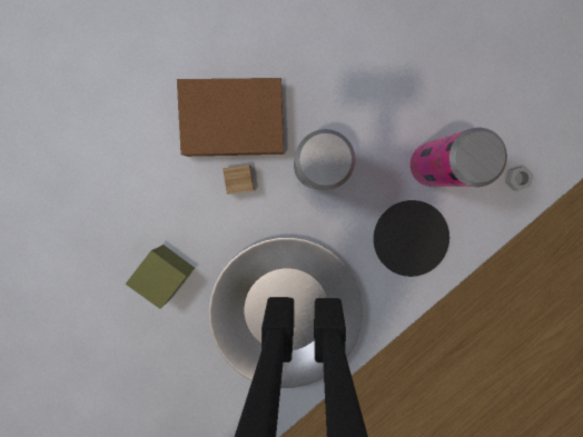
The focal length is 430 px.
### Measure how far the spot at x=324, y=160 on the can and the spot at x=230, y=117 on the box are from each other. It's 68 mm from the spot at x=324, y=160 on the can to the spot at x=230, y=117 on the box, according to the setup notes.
68 mm

